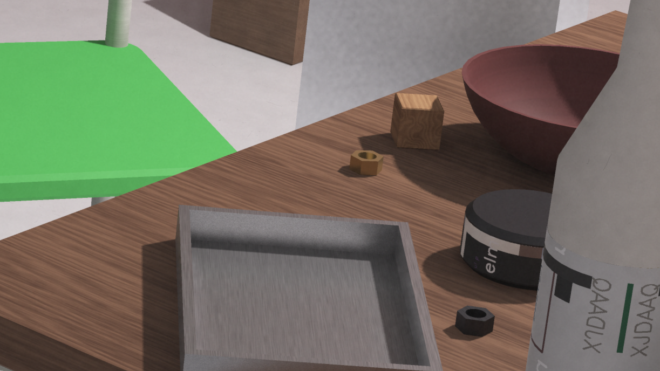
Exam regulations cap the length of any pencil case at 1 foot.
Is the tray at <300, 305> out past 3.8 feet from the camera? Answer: yep
